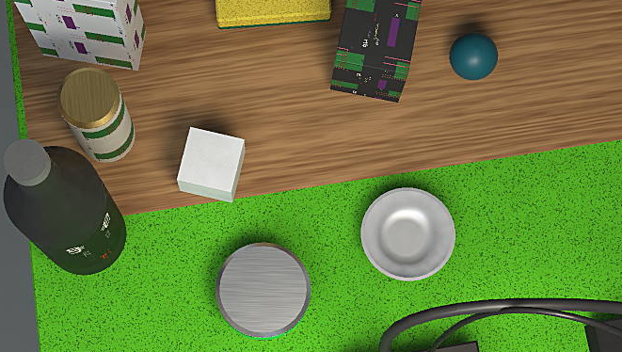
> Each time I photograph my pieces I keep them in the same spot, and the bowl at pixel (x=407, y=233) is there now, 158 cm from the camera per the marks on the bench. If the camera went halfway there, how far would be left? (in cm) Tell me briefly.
It works out to 79 cm.
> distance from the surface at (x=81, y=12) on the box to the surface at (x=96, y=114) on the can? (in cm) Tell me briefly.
I get 11 cm.
